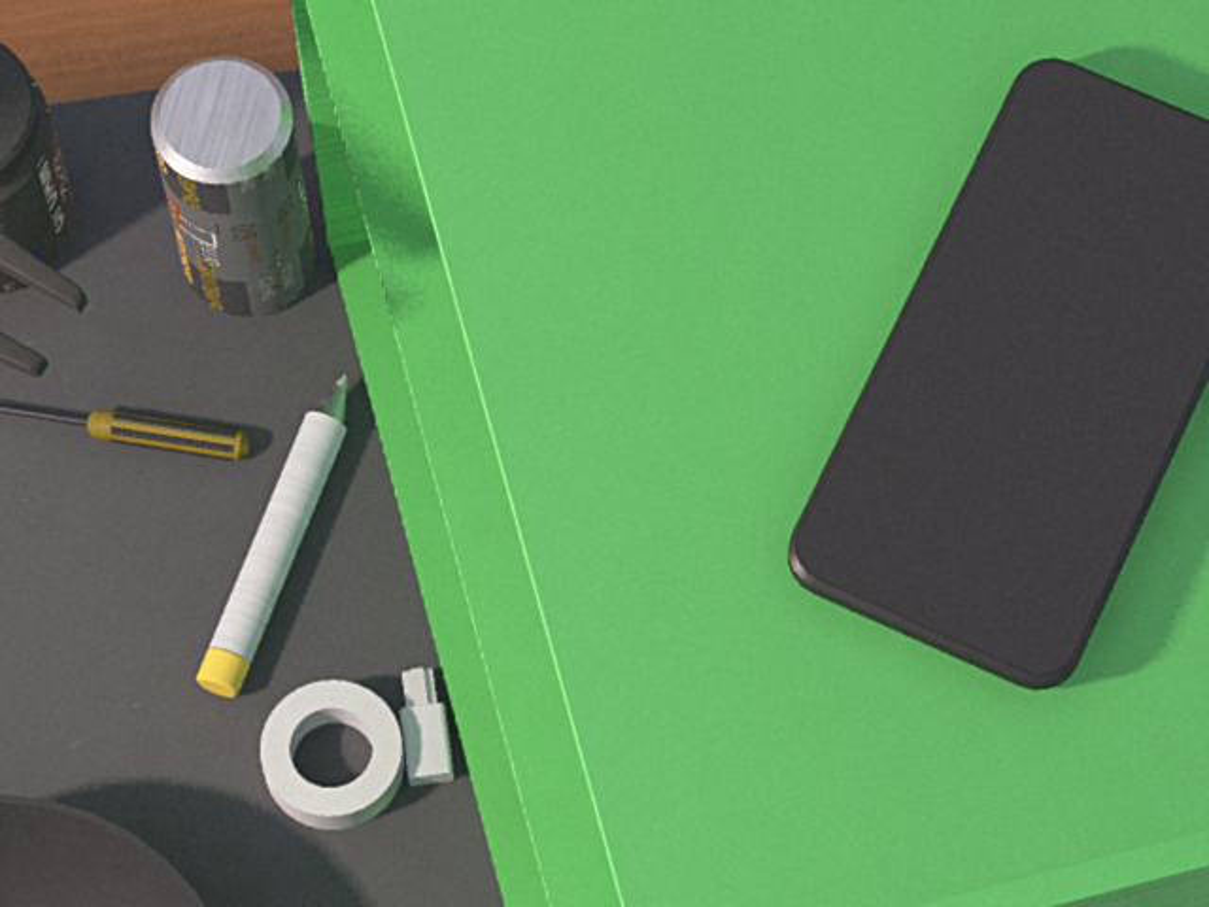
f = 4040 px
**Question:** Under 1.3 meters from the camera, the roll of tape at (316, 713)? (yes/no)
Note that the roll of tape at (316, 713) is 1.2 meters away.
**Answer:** Yes

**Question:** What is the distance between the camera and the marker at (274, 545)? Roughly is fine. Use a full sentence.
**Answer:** The camera is separated from the marker at (274, 545) by 1.2 meters.

